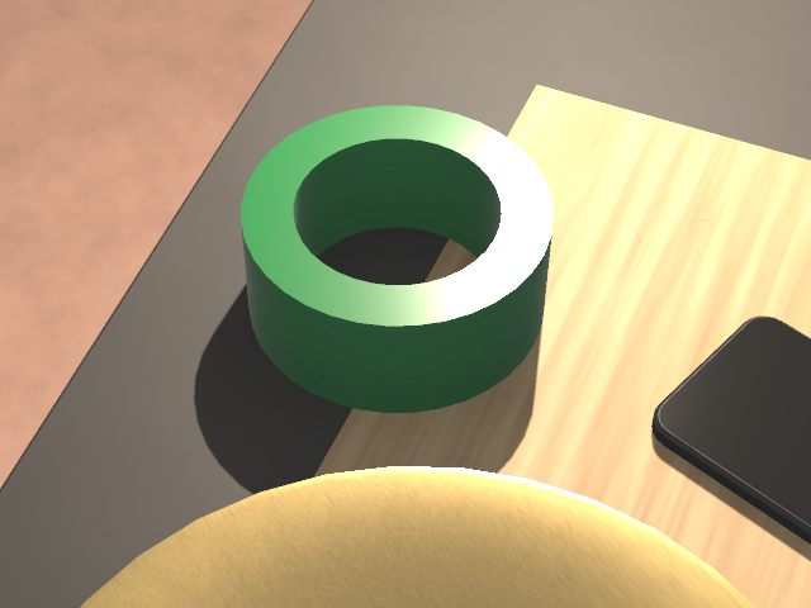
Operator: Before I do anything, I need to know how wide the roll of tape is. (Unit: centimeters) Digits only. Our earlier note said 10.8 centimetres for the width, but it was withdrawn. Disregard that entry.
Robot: 10.9
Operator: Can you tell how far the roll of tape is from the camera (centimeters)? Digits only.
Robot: 57
